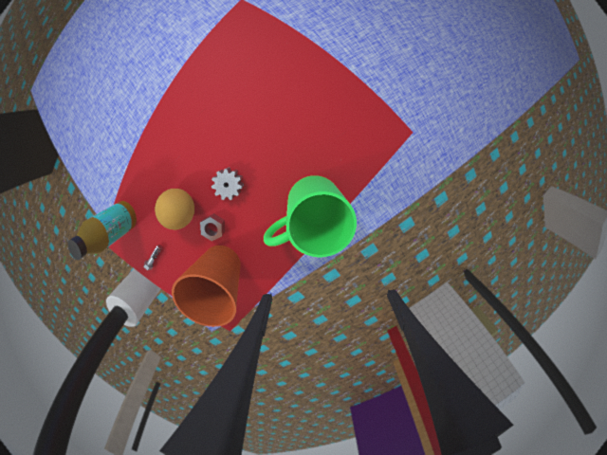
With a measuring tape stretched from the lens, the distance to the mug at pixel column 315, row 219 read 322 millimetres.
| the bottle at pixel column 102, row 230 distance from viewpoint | 230 millimetres |
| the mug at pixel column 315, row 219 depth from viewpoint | 322 millimetres |
